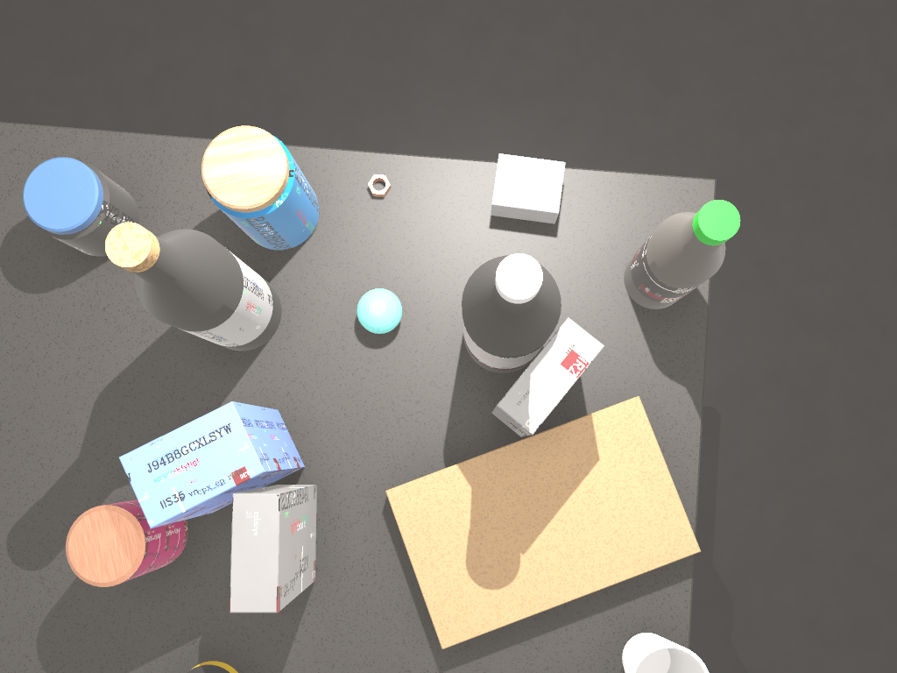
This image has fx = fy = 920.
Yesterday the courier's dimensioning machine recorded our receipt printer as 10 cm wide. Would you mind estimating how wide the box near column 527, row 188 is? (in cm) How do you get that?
Distance ≈ 85.5 cm
Endpoints: (495, 184), (561, 193)
Apparent span = √((561 - 495)² + (193 - 184)²) = 67 px
Physical span = distance · apparent span / focal length = 85.5 · 67 / 920 = 6.2 cm
